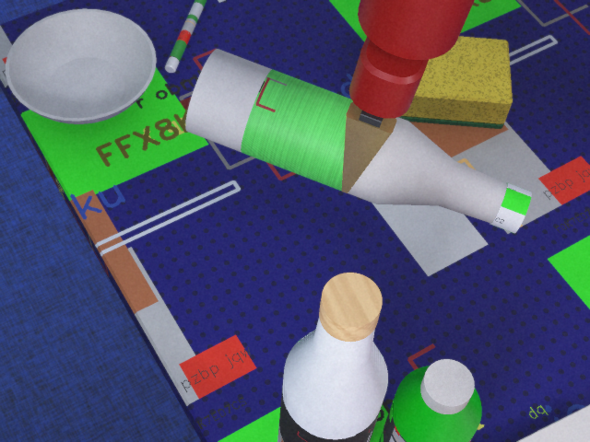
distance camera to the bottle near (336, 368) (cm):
50
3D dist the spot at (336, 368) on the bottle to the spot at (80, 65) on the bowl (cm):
45
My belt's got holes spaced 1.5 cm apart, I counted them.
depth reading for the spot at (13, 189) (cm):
171
